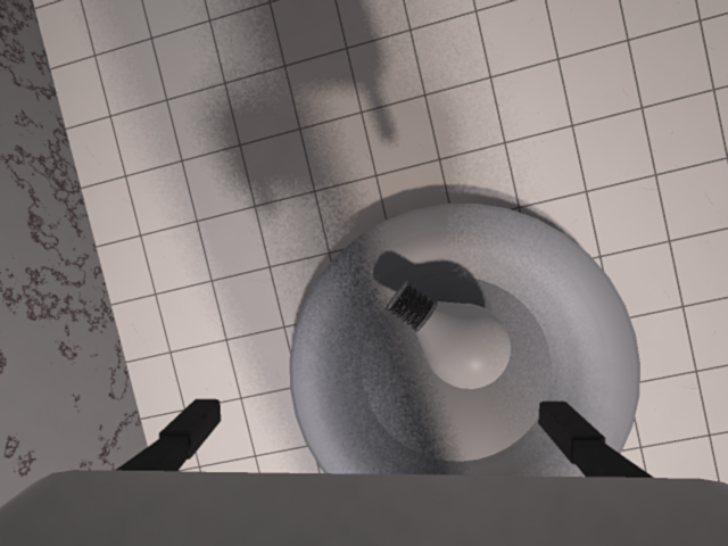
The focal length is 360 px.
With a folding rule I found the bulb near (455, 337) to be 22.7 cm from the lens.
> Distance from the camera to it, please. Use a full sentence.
The bulb near (455, 337) has a depth from the camera of 22.7 cm.
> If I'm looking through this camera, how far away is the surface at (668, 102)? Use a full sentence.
The scene depth at the surface at (668, 102) is 26.6 cm.
